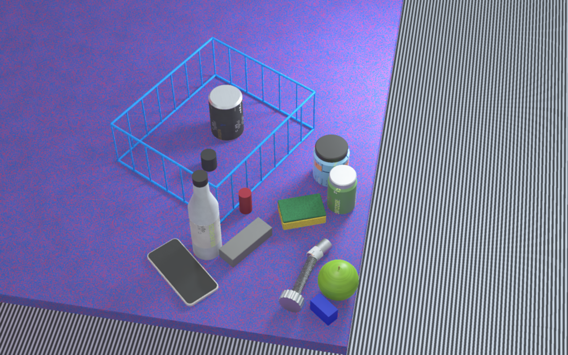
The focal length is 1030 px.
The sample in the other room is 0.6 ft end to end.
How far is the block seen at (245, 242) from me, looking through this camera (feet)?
~6.8 ft

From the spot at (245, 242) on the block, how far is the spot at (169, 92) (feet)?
~1.6 ft

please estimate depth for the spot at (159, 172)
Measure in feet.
~7.4 ft

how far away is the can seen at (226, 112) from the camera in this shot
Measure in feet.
~7.3 ft

